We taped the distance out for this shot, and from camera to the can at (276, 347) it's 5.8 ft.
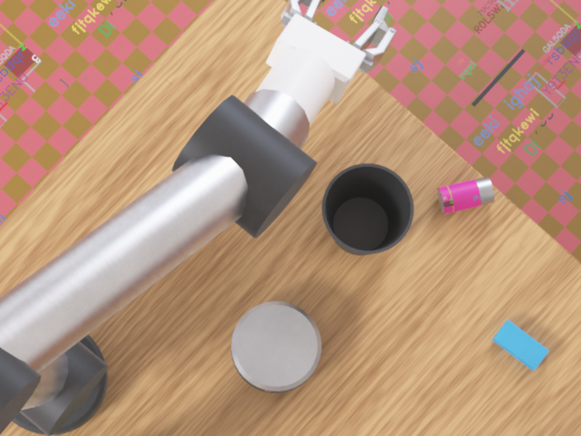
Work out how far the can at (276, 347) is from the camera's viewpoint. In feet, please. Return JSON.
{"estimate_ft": 5.8}
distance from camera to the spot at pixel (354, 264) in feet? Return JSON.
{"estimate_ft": 6}
